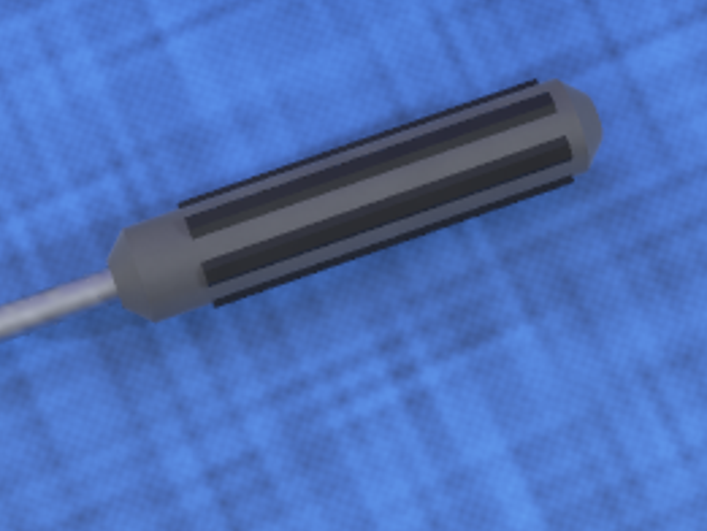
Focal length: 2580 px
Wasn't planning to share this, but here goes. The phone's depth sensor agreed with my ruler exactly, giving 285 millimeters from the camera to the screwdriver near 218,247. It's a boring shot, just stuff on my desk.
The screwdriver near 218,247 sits 285 millimeters from the camera.
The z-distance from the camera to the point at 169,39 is 302 millimeters.
